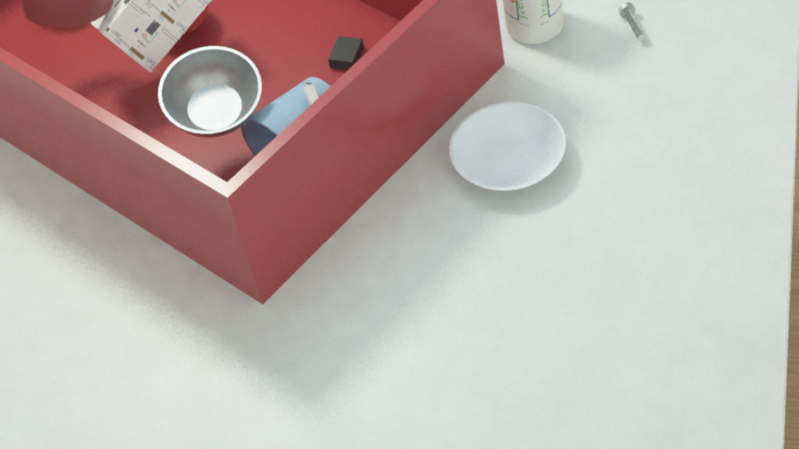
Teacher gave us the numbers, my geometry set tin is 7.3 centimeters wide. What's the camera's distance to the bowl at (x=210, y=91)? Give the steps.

Real span ≈ 10.6 cm
Edges: (158, 91), (261, 91)
Apparent span = 261 - 158 = 103 px
Focal length ≈ 1710 px
Depth = focal length * real span / apparent span = 1710 * 10.6 / 103 = 176.0 cm
